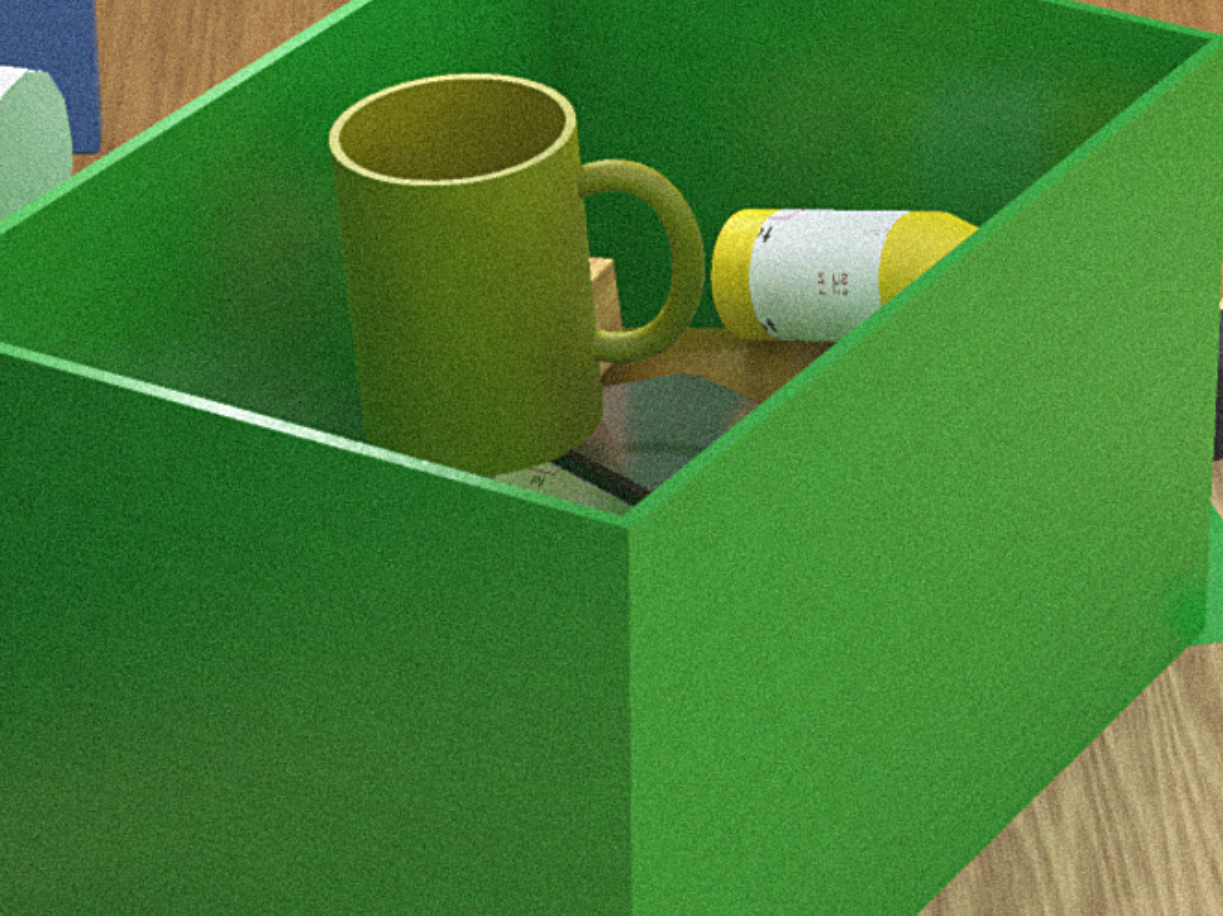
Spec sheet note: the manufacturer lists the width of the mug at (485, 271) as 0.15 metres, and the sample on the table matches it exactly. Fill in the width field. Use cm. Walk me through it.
Physical span ≈ 15.0 cm (from the question)
There's nothing to calculate: the width is 15.0 cm.
